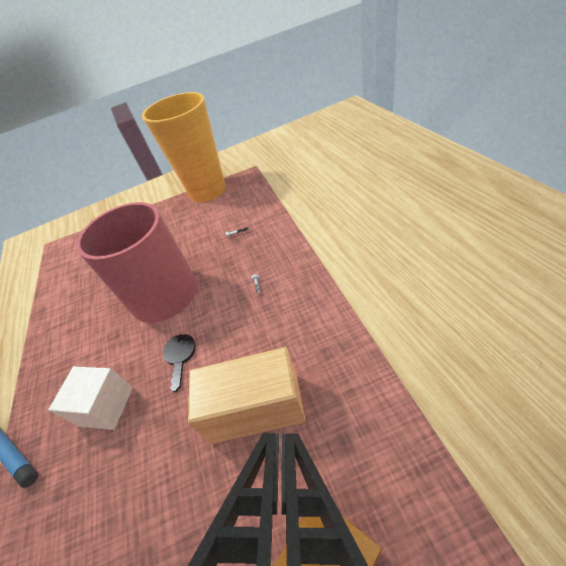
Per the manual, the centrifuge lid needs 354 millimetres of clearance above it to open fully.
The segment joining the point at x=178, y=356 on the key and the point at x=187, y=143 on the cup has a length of 215 millimetres.
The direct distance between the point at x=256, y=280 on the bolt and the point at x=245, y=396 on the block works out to 127 millimetres.
